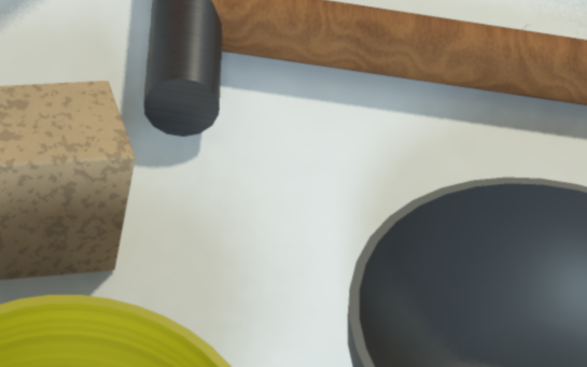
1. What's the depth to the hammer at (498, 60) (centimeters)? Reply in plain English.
It's 76.2 cm away.
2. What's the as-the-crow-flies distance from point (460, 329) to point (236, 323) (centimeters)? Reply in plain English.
I'd say 7.3 cm.
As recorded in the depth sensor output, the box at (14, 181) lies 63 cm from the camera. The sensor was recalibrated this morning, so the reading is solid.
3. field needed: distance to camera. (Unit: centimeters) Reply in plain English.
It's 63 cm away.
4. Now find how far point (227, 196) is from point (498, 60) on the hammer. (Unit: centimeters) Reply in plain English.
12.3 cm
